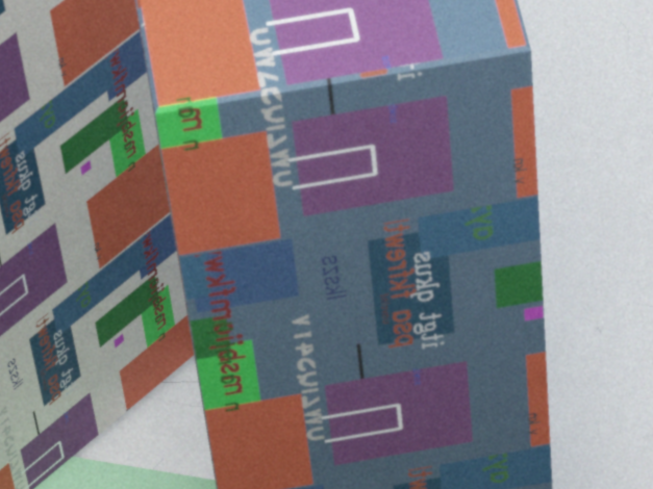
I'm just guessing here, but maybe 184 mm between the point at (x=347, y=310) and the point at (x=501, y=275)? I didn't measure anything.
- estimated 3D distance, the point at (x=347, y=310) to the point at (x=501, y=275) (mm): 30
